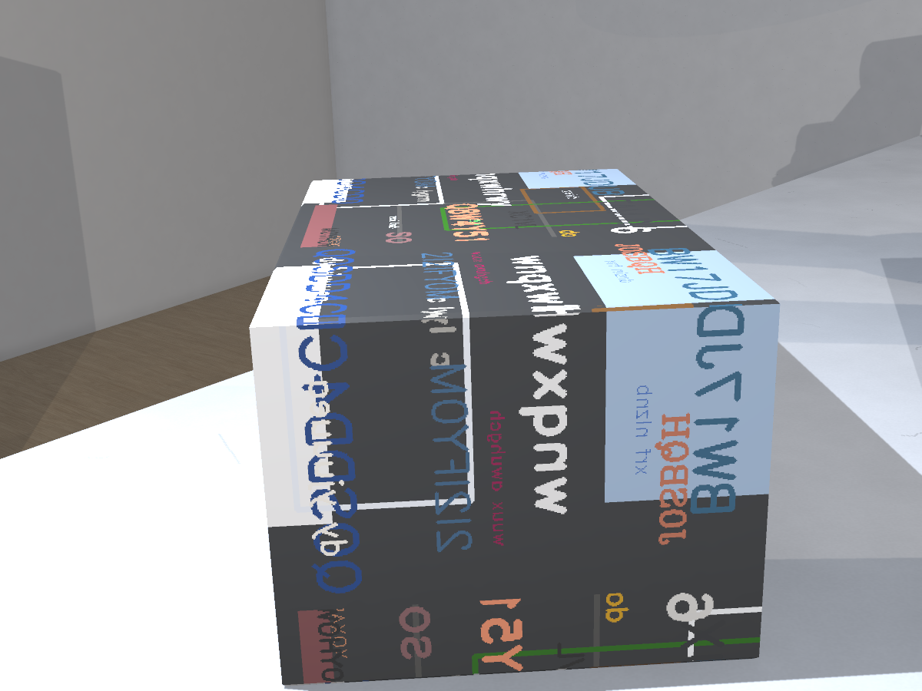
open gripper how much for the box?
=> It's about 9.4 centimeters across.
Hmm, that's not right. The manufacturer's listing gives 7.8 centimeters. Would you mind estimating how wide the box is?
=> That's given as 7.8 centimeters.
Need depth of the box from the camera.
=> The camera is 17 centimeters from the box.
